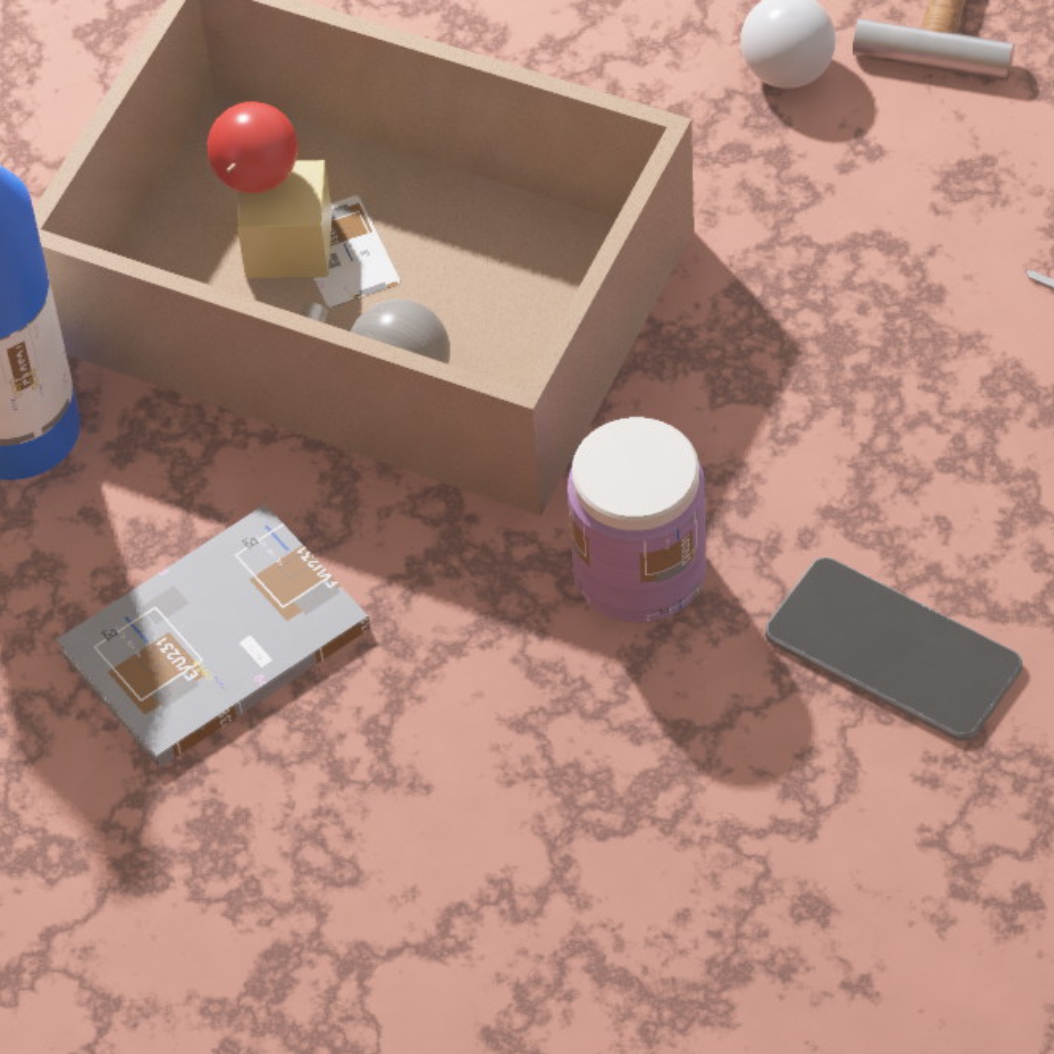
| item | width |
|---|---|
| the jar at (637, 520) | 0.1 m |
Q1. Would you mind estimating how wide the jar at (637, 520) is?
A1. 0.1 m

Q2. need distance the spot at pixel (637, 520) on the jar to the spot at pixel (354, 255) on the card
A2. 0.45 m

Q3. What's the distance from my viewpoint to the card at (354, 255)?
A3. 3.51 m

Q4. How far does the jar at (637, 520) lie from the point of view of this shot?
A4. 3.18 m

